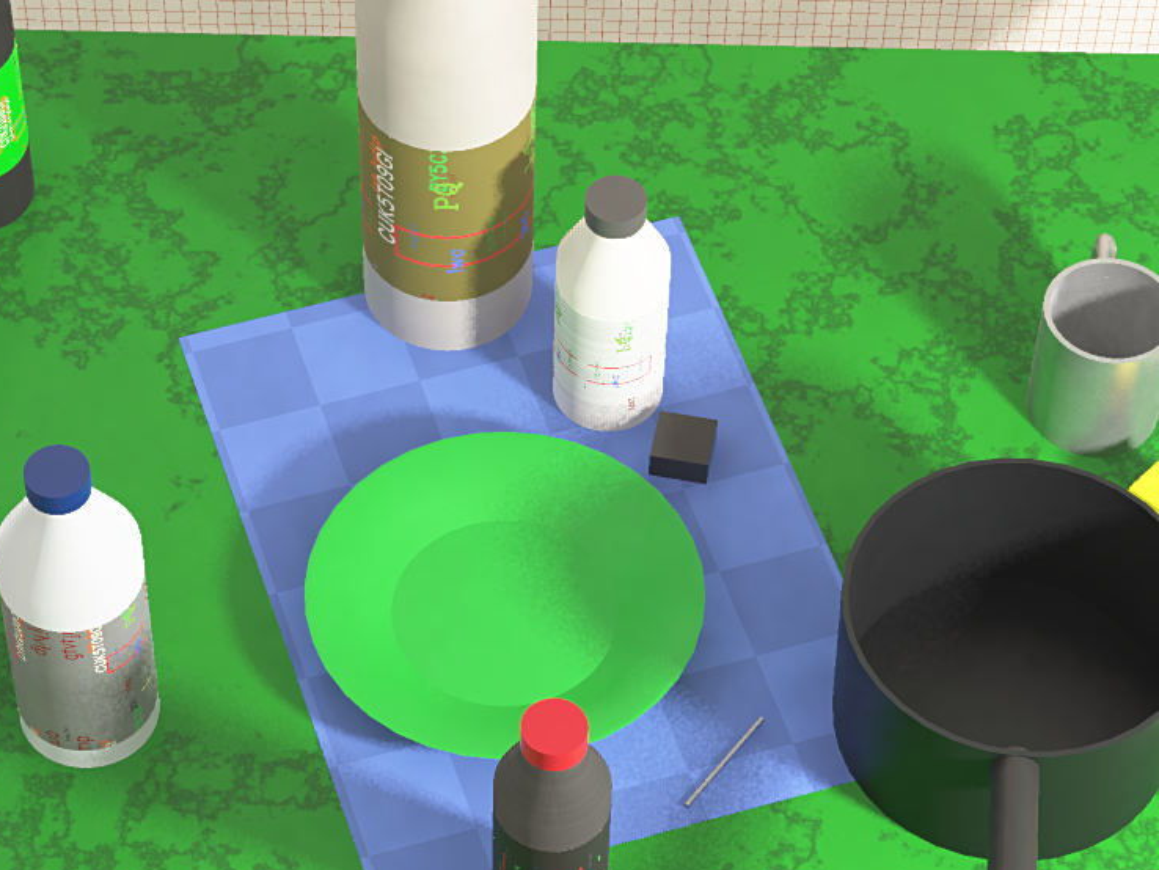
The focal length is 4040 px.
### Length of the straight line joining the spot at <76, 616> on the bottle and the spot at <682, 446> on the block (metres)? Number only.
0.36

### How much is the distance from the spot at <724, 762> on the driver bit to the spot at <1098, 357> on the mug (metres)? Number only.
0.28

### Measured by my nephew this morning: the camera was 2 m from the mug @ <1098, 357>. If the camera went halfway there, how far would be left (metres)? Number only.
1

